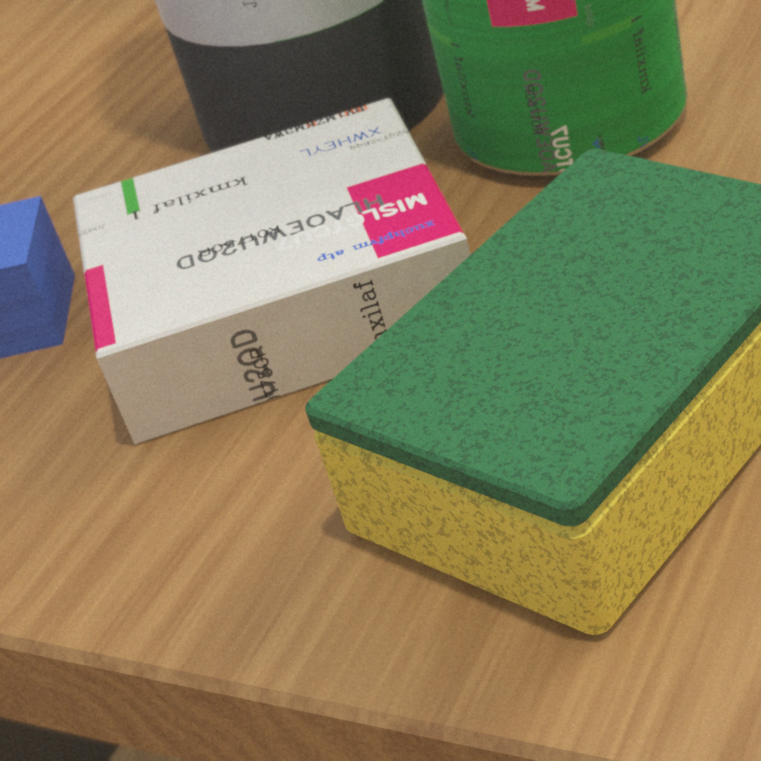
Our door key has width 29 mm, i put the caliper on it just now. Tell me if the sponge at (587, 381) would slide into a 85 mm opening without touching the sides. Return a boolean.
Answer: true
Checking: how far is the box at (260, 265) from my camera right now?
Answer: about 359 mm
